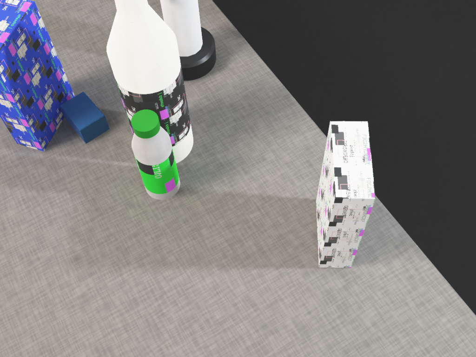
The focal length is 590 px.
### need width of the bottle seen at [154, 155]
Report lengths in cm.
4.4

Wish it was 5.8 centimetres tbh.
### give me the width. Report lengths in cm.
4.4

